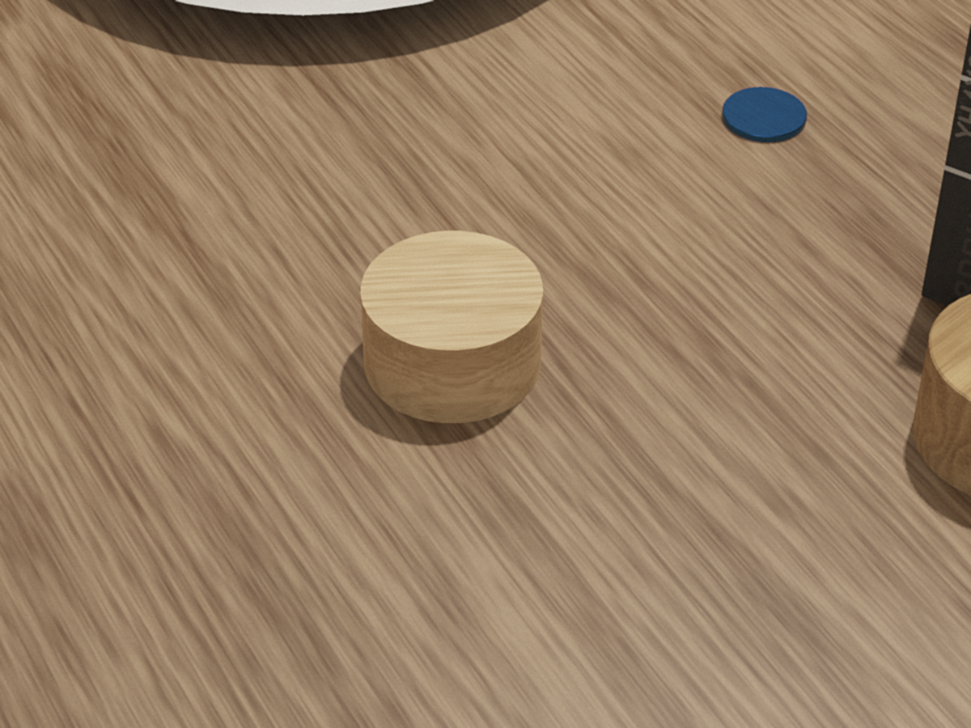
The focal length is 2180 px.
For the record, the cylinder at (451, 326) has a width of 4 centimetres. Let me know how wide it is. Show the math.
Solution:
Physical size ≈ 4.0 cm (your figure)
So the width is 4.0 cm.
